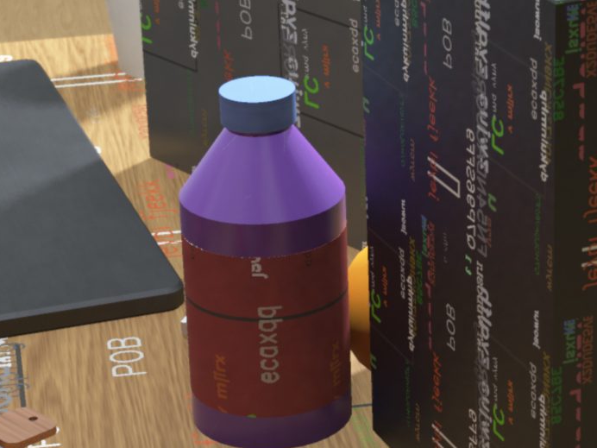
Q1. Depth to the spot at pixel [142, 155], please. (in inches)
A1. 50 inches

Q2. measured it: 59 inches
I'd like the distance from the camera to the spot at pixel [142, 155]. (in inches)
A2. 59 inches

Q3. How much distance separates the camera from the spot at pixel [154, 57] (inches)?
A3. 57.4 inches

